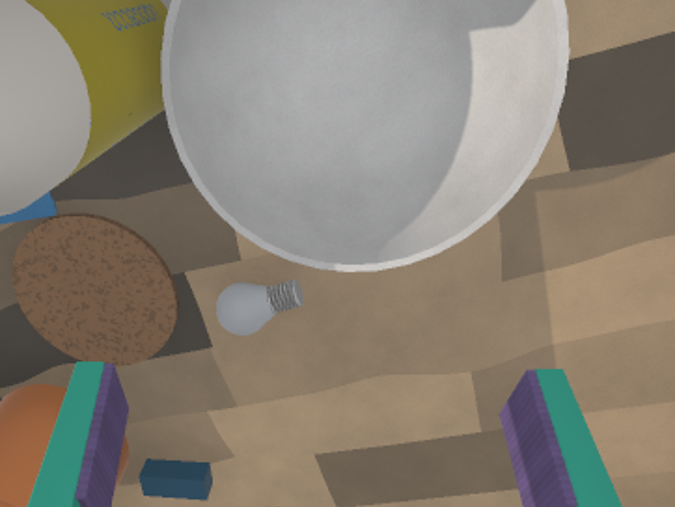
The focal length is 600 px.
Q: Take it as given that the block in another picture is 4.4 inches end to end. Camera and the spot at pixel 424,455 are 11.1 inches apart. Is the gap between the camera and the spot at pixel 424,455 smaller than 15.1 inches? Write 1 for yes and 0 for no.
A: 1
